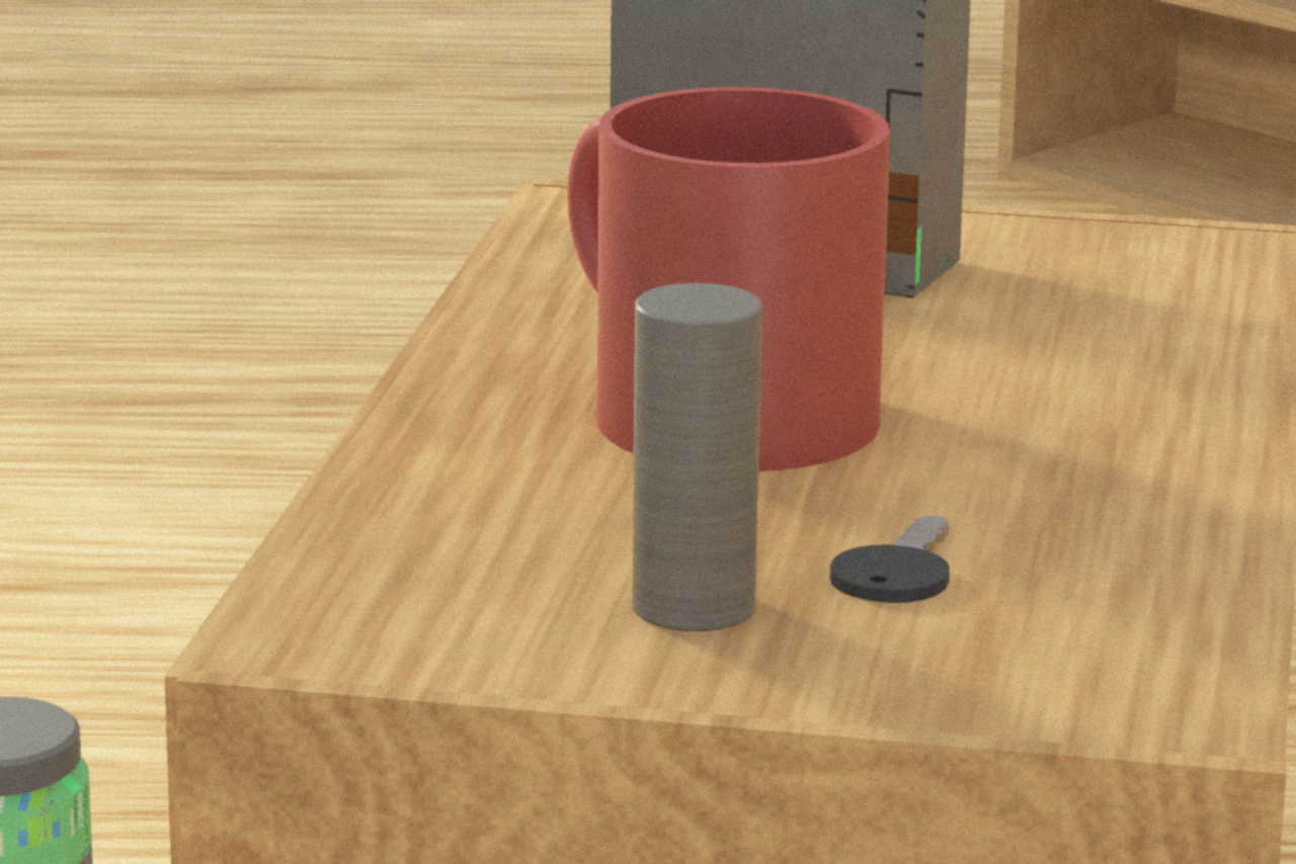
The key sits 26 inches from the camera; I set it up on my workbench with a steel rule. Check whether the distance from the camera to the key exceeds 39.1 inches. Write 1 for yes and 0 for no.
0
